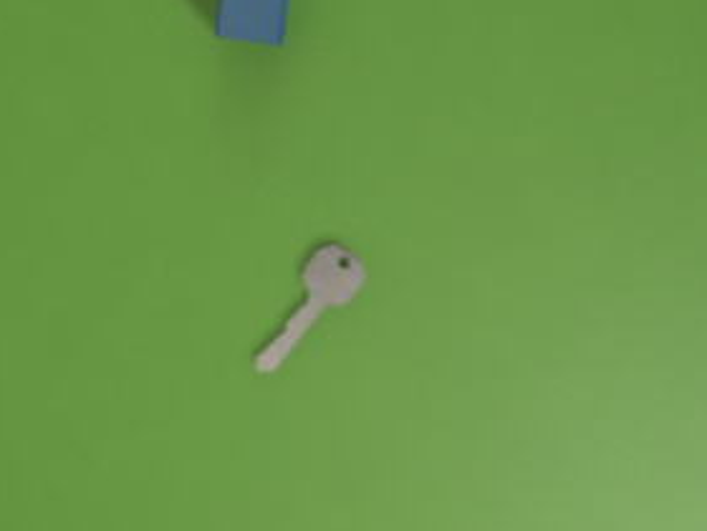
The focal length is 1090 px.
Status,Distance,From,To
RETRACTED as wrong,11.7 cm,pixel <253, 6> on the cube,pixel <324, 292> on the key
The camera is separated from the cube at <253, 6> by 32.4 cm.
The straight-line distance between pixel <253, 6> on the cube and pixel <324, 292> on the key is 9.2 cm.
